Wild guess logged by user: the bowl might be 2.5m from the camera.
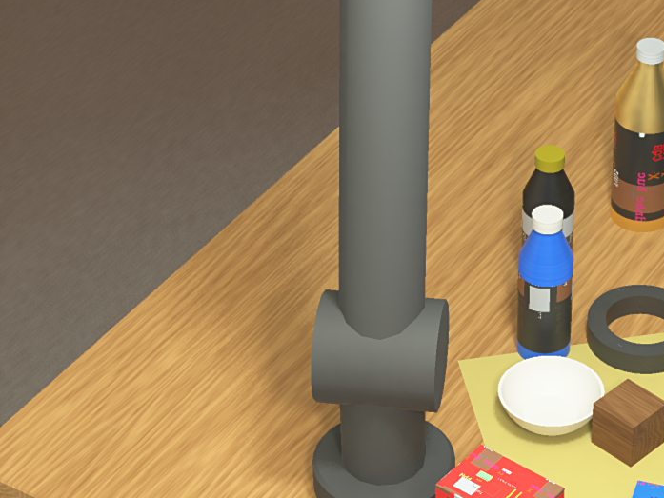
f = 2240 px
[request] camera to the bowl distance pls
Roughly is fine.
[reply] About 2.2m from the camera.
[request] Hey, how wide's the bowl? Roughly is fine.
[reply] That'd be about 0.1m.
